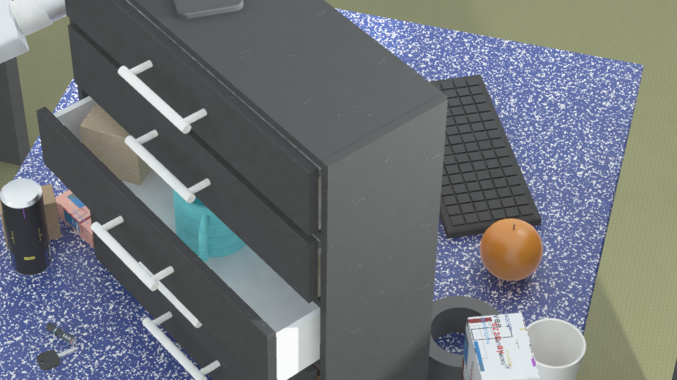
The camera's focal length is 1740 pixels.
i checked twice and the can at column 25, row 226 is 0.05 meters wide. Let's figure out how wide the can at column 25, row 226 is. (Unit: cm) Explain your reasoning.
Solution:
Physical span: about 5.0 cm (your figure)
There's nothing to calculate: the width is 5.0 cm.
